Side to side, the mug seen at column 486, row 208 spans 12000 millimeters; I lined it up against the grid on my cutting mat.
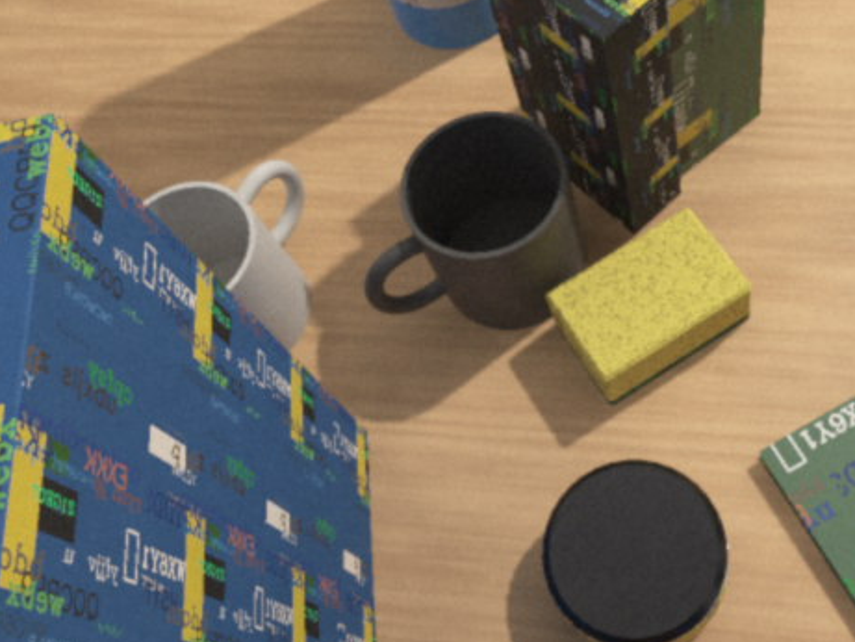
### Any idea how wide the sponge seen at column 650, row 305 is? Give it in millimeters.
90 millimeters

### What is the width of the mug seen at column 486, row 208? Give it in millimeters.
12000 millimeters can't be right. It looks like about 94 millimeters.

